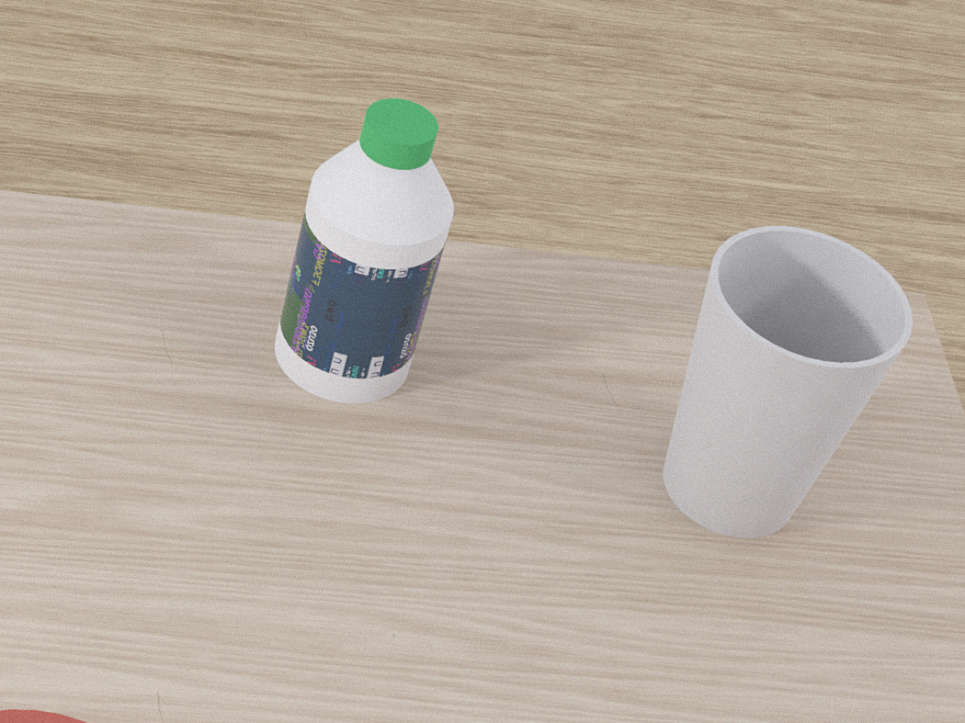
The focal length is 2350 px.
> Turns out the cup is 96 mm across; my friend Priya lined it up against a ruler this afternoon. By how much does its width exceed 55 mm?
41 mm
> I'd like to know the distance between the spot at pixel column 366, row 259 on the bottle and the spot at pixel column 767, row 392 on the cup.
223 mm
